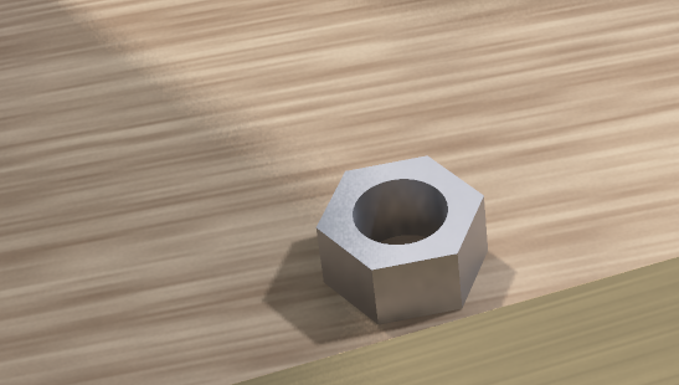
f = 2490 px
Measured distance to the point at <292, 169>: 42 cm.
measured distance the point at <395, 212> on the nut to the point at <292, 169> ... 2.6 cm
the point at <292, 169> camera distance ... 42 cm
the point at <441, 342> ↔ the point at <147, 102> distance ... 8.9 cm
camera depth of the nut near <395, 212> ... 40.2 cm
